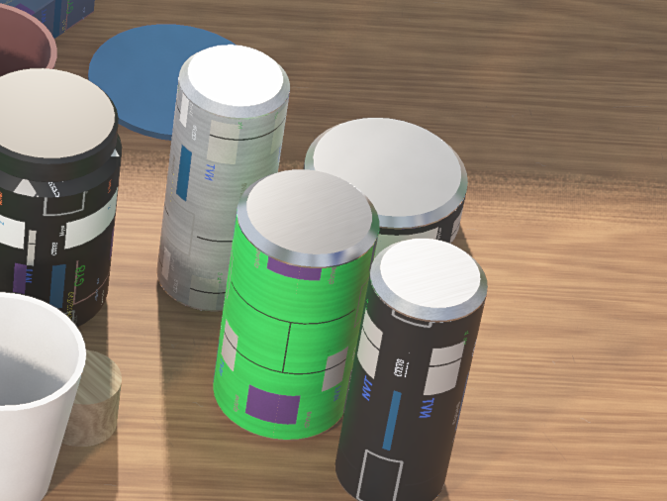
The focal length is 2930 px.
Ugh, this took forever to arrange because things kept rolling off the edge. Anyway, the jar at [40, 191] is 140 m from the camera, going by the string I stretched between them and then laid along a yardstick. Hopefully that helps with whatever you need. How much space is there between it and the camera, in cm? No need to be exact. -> 140 m can't be right. It looks like about 137 centimetres.
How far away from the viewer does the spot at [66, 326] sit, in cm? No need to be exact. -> Roughly 133 centimetres.
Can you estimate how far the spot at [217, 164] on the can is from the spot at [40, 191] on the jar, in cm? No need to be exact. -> Roughly 9 centimetres.
